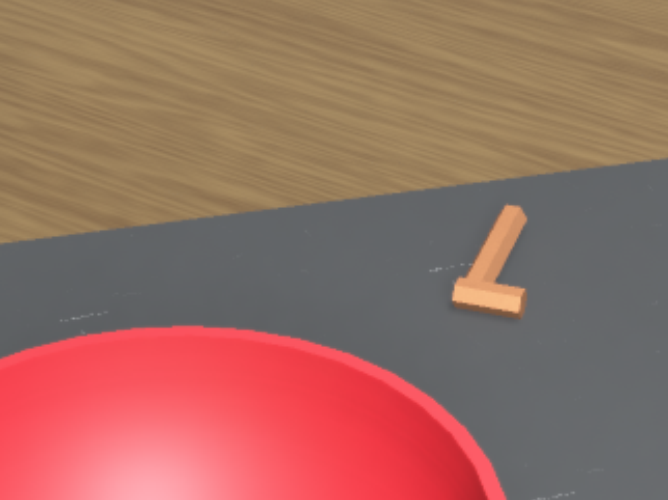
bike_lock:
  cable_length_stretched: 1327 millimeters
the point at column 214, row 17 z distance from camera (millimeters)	3257
